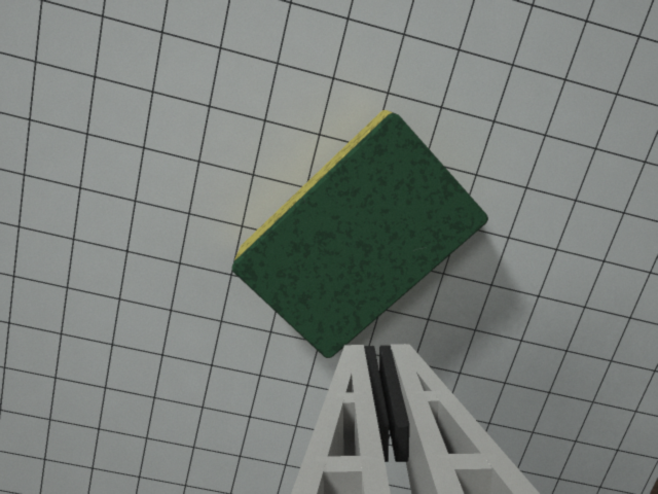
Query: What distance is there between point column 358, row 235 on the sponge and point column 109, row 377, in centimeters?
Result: 14.1 cm
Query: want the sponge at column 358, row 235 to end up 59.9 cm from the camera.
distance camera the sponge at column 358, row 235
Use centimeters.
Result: 21.5 cm
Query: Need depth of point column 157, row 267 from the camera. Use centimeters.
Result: 24.6 cm
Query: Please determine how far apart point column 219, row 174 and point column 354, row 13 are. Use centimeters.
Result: 8.5 cm
